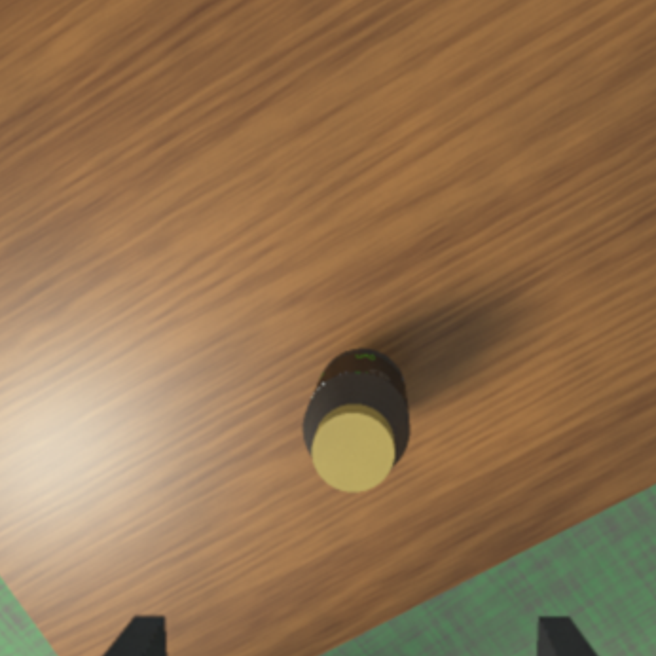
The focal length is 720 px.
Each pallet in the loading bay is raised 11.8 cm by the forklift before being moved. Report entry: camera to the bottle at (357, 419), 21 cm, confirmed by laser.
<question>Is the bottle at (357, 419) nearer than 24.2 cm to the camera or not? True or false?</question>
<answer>True</answer>
